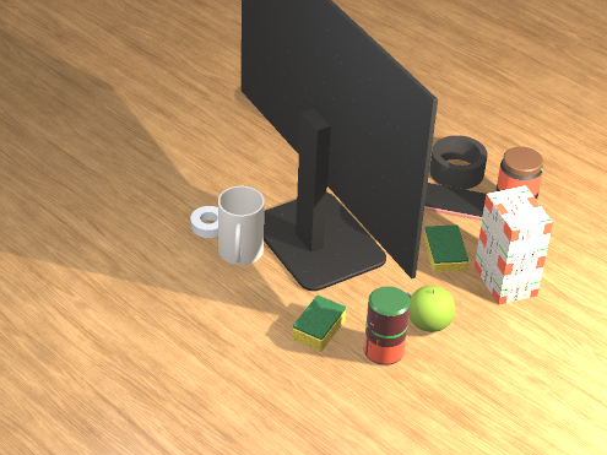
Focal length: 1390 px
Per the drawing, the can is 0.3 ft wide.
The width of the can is 0.3 ft.
